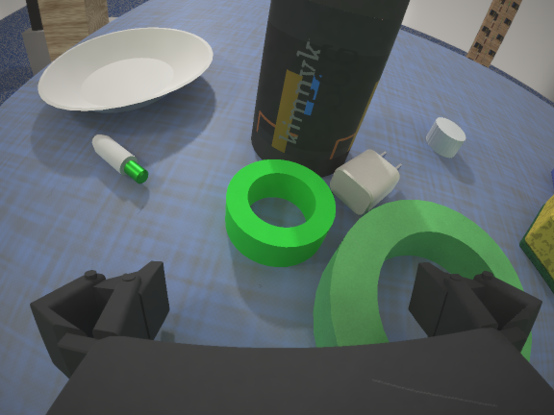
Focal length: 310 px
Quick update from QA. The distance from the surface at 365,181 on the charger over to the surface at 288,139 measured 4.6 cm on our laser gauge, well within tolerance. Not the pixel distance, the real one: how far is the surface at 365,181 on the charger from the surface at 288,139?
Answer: 4.6 cm.
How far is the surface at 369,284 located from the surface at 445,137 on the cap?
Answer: 15.8 cm.
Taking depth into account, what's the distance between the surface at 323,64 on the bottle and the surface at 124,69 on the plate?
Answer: 18.9 cm.
